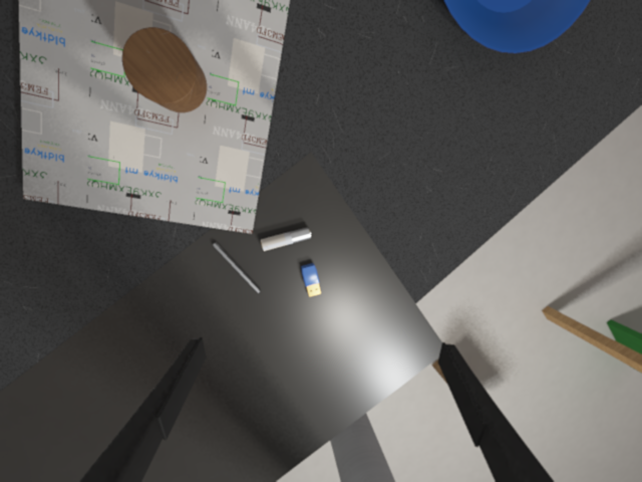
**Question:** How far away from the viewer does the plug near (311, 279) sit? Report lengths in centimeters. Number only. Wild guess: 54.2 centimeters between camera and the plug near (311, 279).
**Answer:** 28.1

